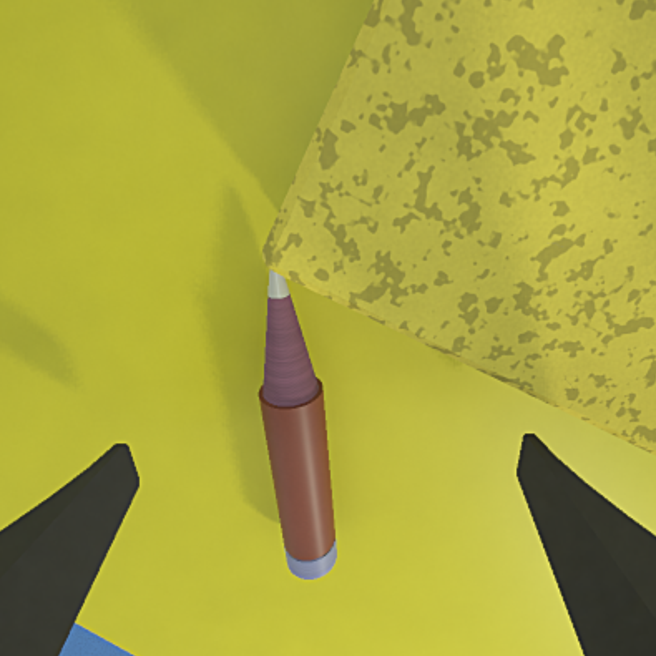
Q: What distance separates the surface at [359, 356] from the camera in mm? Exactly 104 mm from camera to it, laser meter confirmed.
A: 104 mm
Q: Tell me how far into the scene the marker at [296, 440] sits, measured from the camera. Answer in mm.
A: about 97 mm
